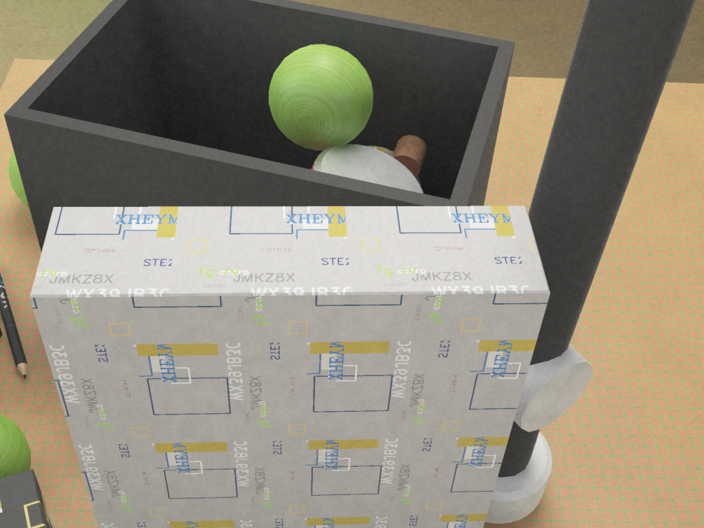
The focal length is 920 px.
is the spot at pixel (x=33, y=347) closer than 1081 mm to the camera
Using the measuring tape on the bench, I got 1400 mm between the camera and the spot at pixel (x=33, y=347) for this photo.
no
